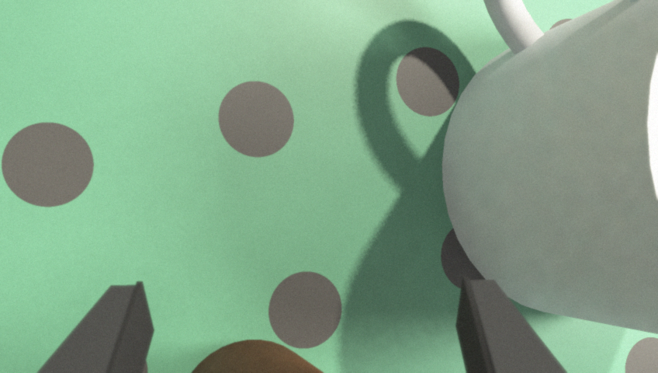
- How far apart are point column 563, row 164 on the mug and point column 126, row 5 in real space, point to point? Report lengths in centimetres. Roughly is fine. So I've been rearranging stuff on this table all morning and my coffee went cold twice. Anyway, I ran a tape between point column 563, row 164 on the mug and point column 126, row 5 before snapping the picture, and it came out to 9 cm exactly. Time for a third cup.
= 9
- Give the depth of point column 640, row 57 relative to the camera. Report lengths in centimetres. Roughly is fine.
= 10
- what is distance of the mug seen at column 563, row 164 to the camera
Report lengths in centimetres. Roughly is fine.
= 11
